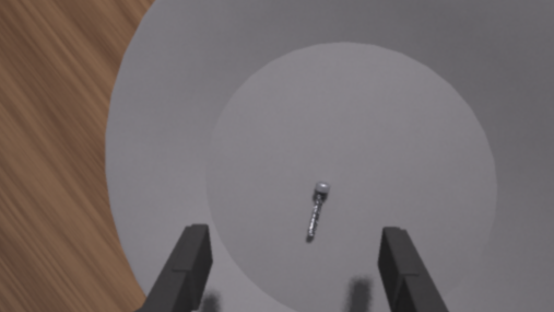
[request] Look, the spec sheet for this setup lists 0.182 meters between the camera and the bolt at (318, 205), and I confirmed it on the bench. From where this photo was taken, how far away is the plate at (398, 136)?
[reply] That's 0.168 meters.
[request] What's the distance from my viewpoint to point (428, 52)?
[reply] 0.156 meters from the camera.
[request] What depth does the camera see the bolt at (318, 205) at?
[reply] Depth: 0.182 meters.
